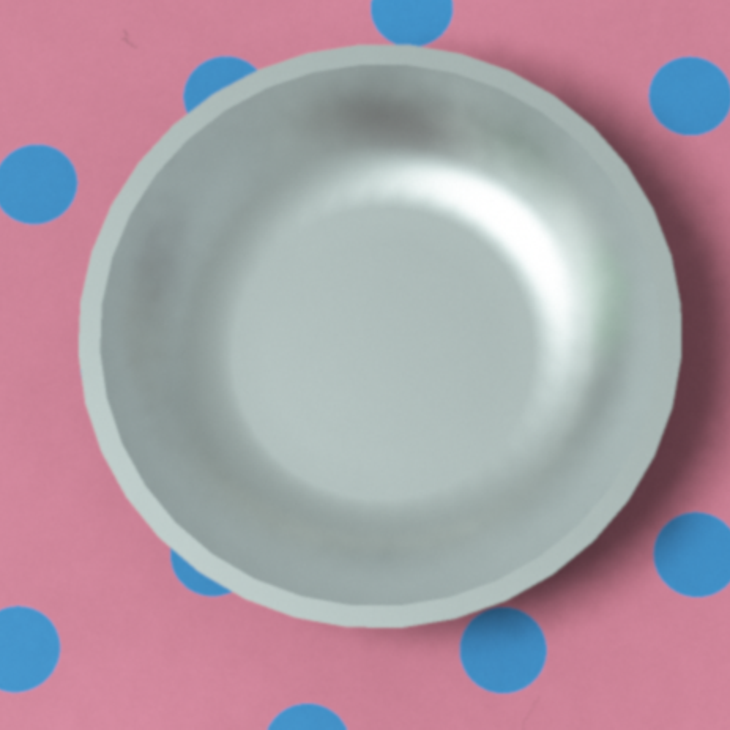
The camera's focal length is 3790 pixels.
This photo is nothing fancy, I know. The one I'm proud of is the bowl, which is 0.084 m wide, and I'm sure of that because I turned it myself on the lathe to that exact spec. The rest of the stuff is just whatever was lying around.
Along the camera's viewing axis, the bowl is 0.543 m out.
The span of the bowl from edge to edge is 0.084 m.
